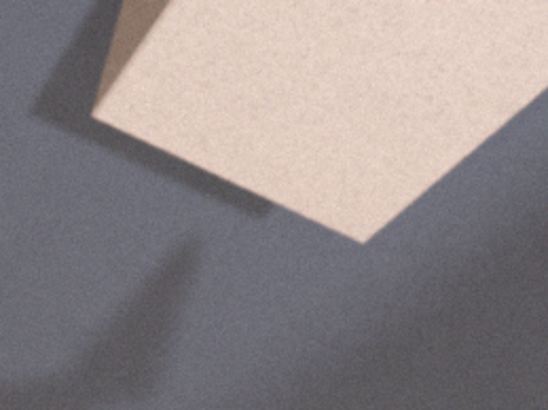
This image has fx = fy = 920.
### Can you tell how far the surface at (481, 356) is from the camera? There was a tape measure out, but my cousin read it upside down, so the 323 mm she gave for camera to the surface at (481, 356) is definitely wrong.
Approximately 341 mm

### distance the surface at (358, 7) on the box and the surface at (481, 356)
Approximately 203 mm

